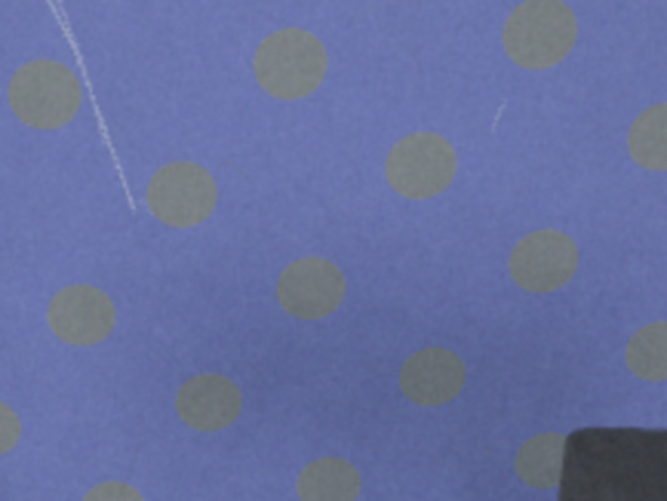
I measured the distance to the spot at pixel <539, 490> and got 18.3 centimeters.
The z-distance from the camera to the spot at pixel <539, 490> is 18.3 centimeters.
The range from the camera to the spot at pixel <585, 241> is 16.8 centimeters.
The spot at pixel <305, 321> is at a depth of 16.7 centimeters.
